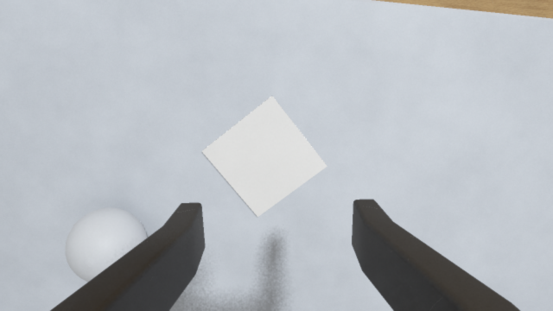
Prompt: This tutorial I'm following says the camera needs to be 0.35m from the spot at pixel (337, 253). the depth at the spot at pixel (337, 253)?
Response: Somewhere near 0.322m.

